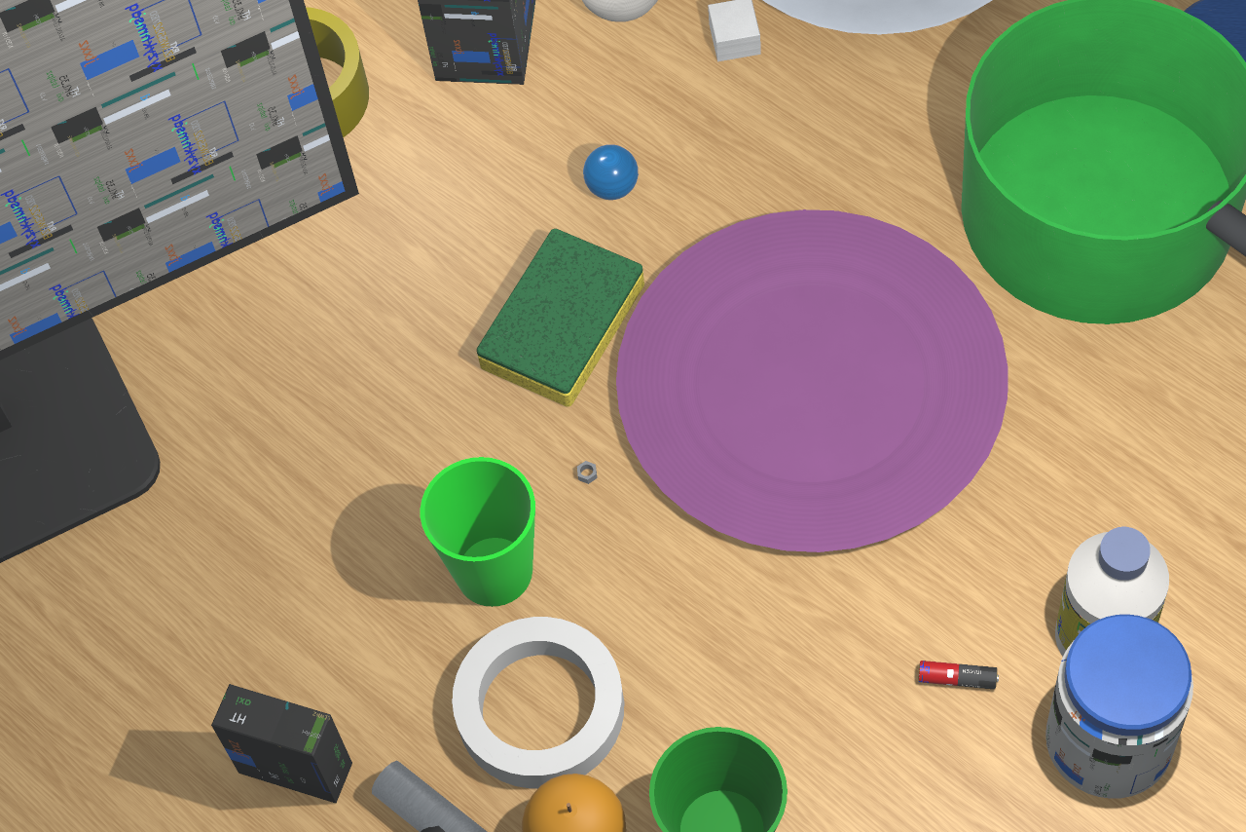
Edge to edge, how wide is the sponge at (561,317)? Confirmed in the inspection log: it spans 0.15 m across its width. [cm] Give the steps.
Actual span ≈ 15.0 cm (as stated)
There's nothing to calculate: the width is 15.0 cm.
